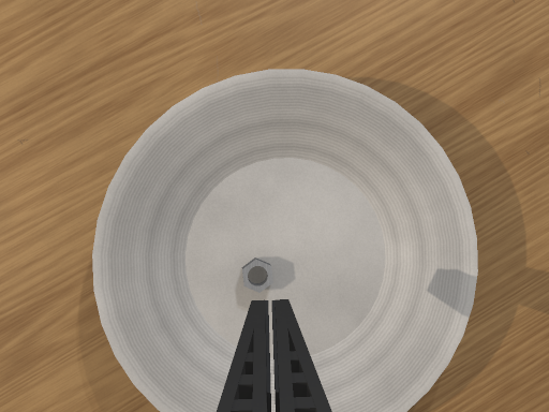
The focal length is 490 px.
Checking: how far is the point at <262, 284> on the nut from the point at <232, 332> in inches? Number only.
1

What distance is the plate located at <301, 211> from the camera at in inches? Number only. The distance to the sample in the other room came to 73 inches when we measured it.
9

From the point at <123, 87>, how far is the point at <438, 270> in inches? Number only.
6

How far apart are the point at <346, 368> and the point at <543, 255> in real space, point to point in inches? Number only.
4

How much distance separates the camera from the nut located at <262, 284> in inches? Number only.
8

